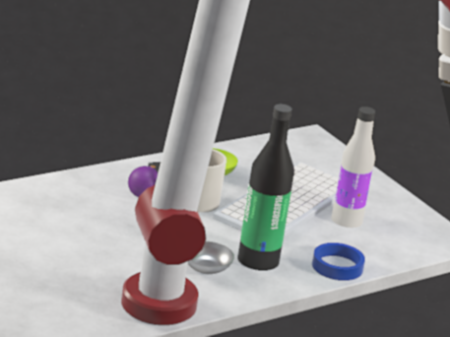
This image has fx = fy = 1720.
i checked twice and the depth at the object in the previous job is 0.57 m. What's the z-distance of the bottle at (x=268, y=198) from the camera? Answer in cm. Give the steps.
Physical span ≈ 7.5 cm
Endpoints: (248, 183), (291, 191)
Span in pixels = √((291 − 248)² + (191 − 183)²) = 44 px
Depth = focal length × physical span / span in pixels = 1720 × 7.5 / 44 = 293.2 cm
